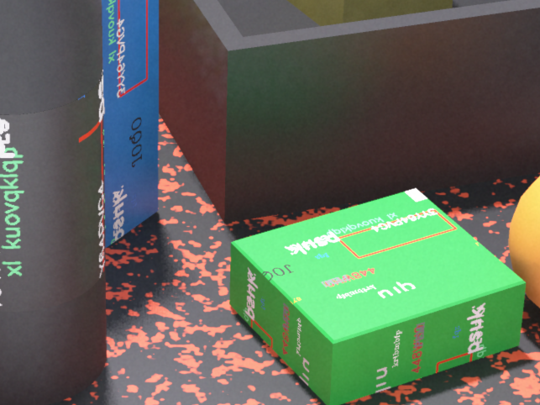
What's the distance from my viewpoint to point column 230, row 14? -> 40.1 in.
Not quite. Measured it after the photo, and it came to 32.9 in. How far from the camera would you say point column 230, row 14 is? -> 32.9 in.
